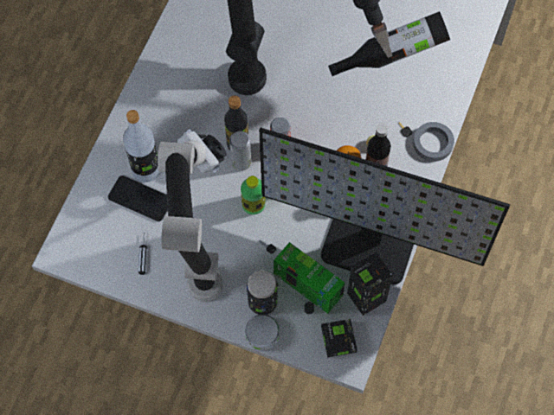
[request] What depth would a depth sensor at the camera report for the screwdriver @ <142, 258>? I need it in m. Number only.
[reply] 2.93
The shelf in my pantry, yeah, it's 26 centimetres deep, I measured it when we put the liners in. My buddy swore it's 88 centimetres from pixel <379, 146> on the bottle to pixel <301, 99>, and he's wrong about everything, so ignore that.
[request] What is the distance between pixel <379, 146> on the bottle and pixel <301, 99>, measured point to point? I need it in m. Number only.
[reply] 0.34
